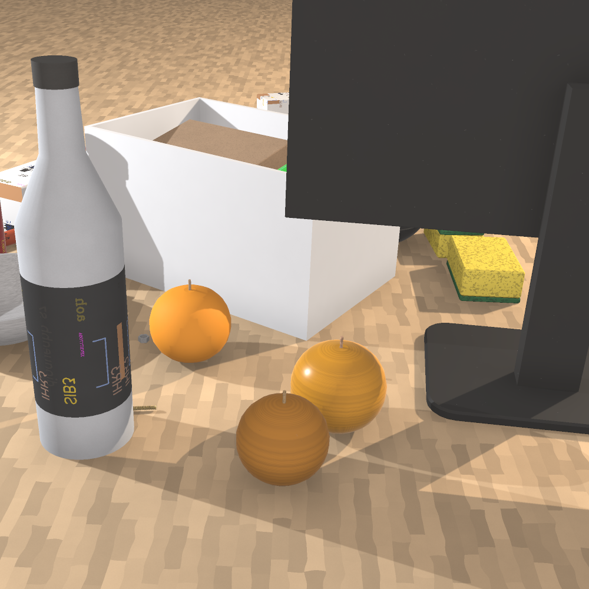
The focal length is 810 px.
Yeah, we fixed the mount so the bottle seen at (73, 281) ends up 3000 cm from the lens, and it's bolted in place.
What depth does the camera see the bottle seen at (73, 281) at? It looks closer to 57 cm, so I'd double-check that 3000 cm.
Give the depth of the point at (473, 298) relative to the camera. 91.7 cm
